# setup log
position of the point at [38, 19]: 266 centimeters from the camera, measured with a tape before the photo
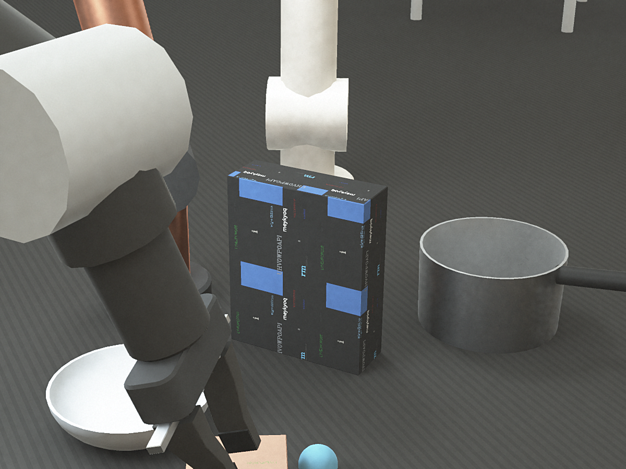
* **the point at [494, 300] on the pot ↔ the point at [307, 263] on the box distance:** 21 centimeters
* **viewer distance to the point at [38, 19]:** 266 centimeters
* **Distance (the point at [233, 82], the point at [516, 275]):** 102 centimeters
